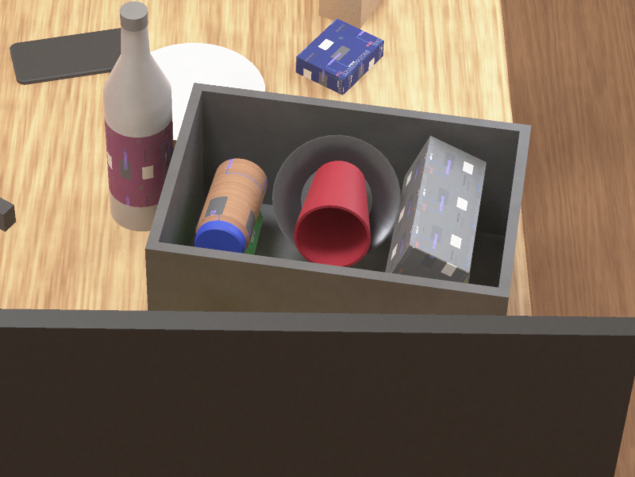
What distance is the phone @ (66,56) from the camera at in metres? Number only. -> 2.69
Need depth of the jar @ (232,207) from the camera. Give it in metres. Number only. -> 2.35
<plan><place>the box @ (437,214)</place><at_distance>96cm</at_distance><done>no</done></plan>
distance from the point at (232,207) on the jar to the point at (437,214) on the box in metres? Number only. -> 0.23
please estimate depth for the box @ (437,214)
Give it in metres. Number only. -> 2.3
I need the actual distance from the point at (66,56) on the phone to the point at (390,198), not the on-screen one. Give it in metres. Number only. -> 0.54
